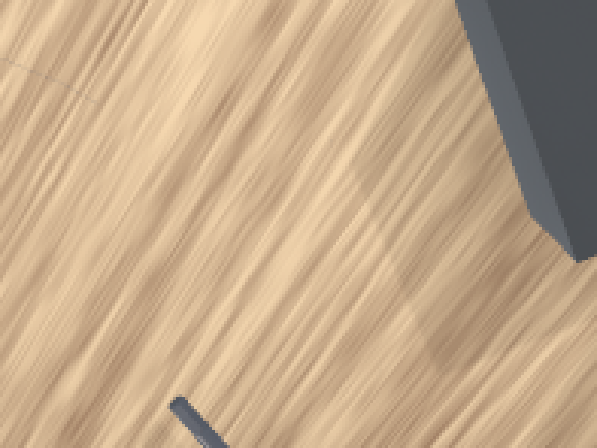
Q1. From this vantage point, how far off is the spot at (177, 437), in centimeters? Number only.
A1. 24.1

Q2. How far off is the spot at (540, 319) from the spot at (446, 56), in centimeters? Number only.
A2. 7.2

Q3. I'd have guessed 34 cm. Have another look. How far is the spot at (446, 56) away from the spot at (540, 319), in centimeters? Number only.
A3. 7.2

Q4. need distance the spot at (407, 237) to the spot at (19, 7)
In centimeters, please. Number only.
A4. 10.6

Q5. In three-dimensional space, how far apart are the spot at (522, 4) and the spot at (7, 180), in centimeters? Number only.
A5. 12

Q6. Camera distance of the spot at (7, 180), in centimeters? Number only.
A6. 21.3

